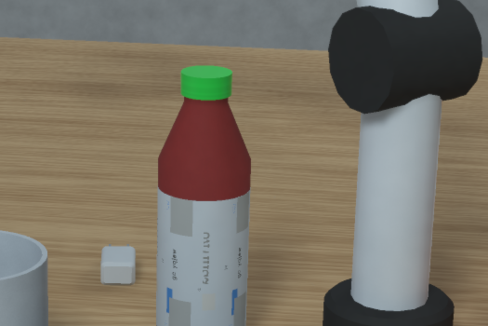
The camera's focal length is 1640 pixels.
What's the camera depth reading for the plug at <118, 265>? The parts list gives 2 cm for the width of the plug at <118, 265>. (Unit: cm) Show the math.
Real size = 2.0 cm (from the question)
Edges: (101, 264), (135, 264)
Apparent size = 135 − 101 = 34 px
Depth = focal length × real size / apparent size = 1640 × 2.0 / 34 = 96.5 cm
